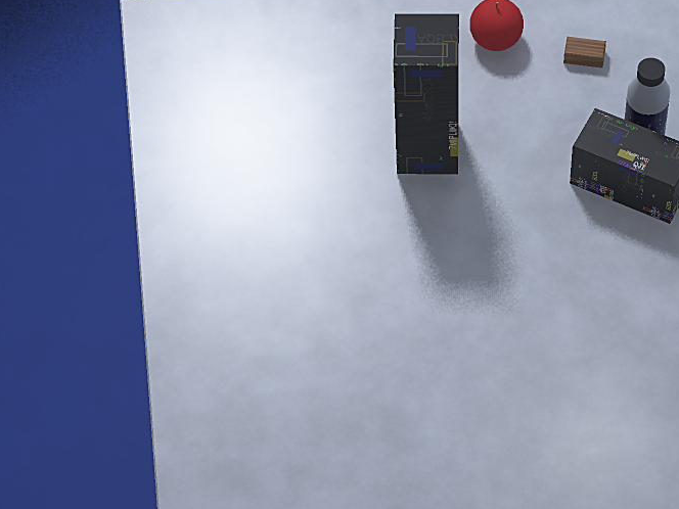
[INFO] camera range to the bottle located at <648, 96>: 256 cm
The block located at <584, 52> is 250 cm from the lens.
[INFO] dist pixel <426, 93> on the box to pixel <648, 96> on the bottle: 23 cm
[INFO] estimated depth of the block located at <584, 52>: 250 cm
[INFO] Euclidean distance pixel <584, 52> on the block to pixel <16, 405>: 97 cm
